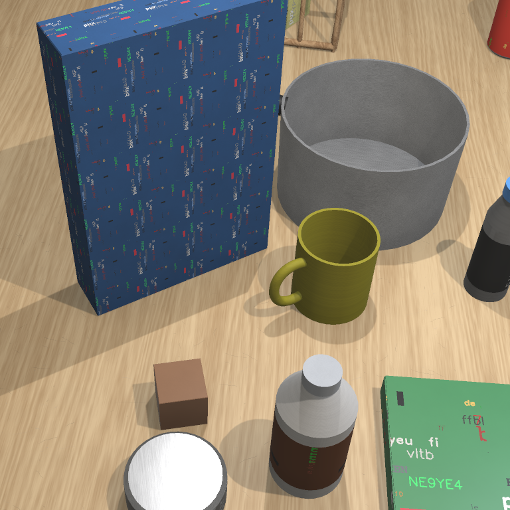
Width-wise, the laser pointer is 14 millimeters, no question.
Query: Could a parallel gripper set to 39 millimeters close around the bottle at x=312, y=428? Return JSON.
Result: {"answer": false}
